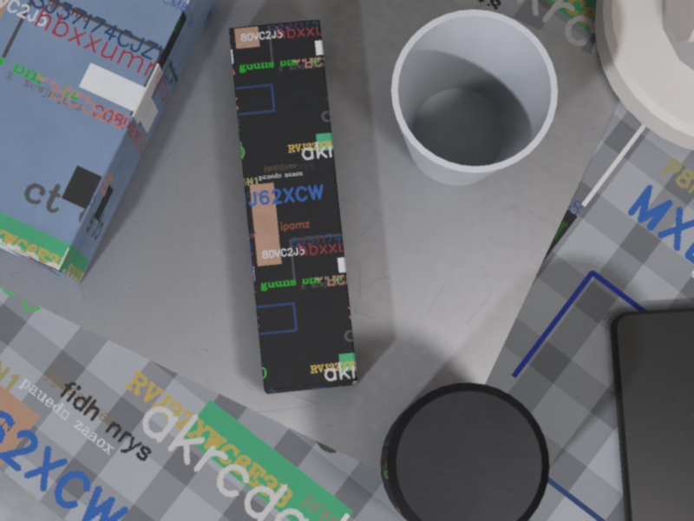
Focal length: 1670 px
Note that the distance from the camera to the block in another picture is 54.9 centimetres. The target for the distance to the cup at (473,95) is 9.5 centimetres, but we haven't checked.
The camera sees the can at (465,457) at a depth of 75.5 centimetres.
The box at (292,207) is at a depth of 84.1 centimetres.
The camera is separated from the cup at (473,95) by 88.4 centimetres.
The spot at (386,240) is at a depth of 87.8 centimetres.
